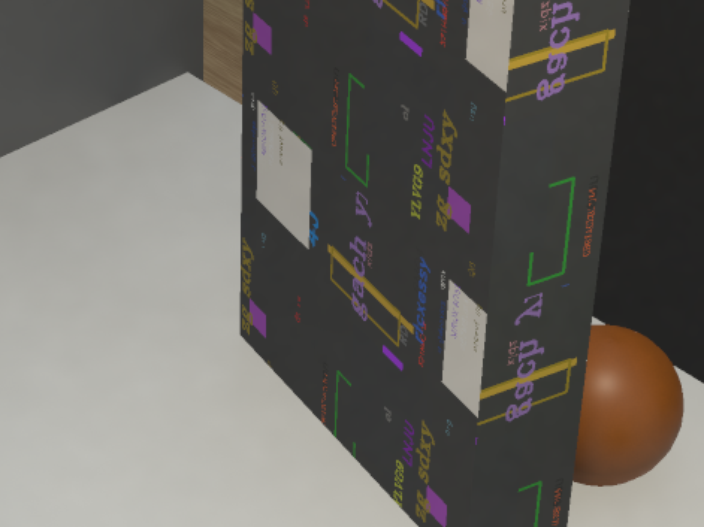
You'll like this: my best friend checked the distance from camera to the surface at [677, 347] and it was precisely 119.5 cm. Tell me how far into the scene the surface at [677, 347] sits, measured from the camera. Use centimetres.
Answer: 119.5 cm
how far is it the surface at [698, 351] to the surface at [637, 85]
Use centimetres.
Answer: About 13.1 cm
